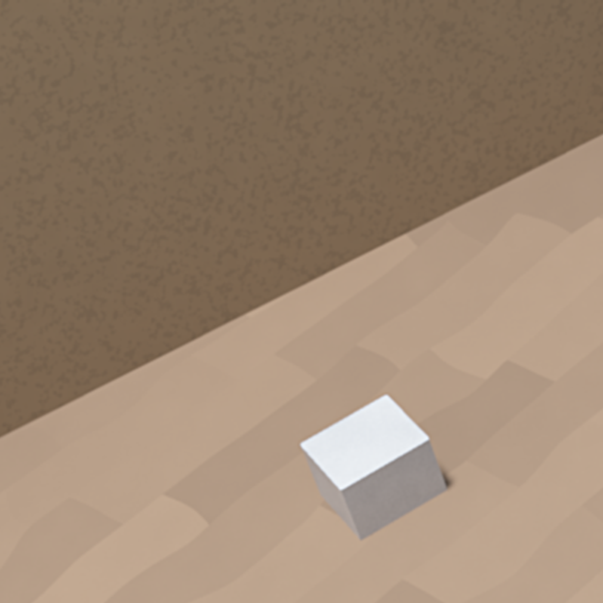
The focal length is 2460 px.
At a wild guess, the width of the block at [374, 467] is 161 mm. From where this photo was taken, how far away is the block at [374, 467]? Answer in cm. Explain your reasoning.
Physical span ~ 3.4 cm
Endpoints: (323, 496), (426, 437)
Span in pixels = sqrt((426 - 323)**2 + (496 - 437)**2) = 119 px
Depth = focal length * physical span / span in pixels = 2460 * 3.4 / 119 = 70.3 cm
